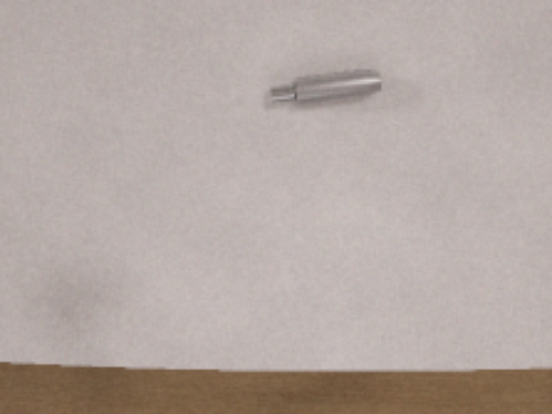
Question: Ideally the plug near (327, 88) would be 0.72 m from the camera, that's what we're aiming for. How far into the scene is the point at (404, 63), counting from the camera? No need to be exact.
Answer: 0.3 m.

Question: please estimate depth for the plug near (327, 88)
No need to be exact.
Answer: 0.29 m.

